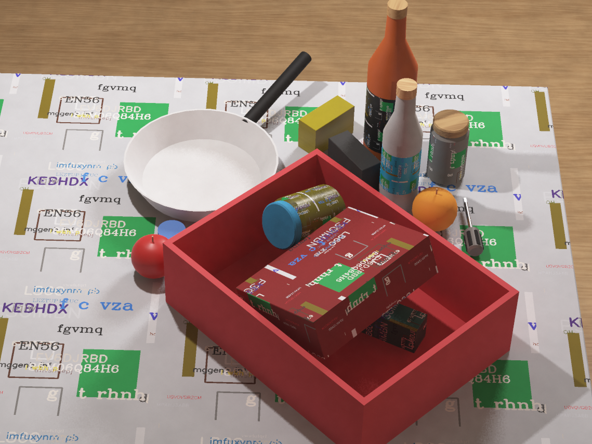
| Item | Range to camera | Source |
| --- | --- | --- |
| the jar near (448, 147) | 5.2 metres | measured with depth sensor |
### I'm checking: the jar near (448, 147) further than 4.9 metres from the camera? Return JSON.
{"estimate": true}

